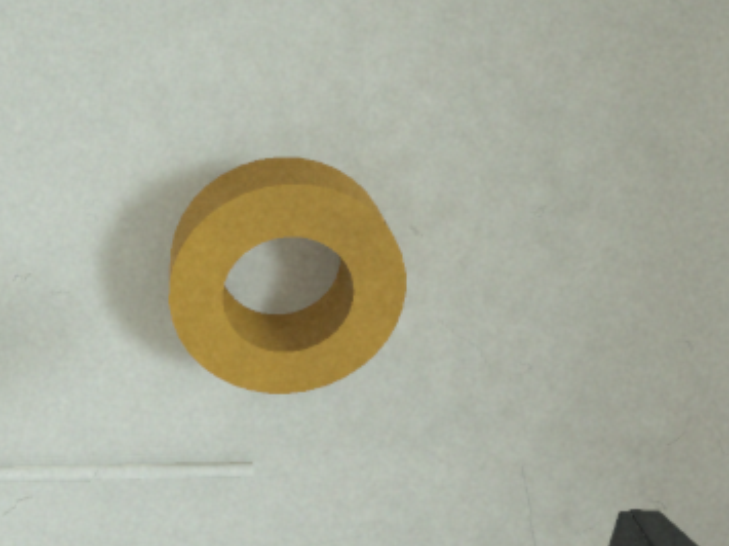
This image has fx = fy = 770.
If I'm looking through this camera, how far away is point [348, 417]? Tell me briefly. 0.23m, roughly.
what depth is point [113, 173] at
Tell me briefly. 0.181m, roughly.
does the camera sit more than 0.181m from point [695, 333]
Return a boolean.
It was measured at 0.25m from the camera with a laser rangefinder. true
